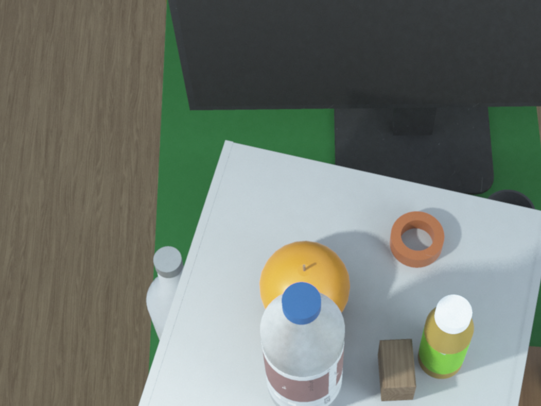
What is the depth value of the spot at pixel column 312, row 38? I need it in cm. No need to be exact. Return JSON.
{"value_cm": 138}
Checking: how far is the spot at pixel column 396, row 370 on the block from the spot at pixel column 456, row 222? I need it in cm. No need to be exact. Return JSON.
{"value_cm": 18}
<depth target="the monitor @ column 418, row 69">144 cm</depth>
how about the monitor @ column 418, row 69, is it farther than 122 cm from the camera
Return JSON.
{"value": true}
